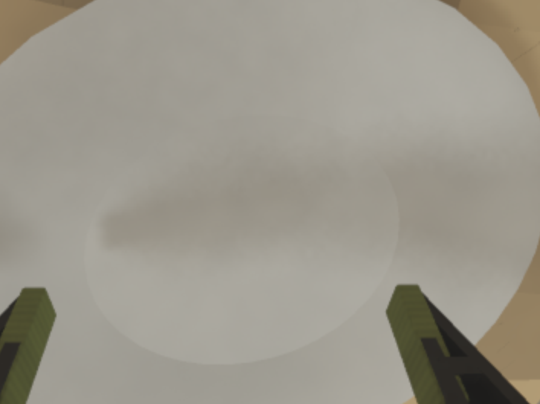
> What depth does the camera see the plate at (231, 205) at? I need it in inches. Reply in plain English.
The depth of the plate at (231, 205) is 4.6 in.
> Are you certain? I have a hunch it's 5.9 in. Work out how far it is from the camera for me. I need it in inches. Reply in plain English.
The plate at (231, 205) has a depth from the camera of 4.6 in.
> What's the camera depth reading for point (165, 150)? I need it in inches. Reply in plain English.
Along the camera's viewing axis, point (165, 150) is 4 in out.
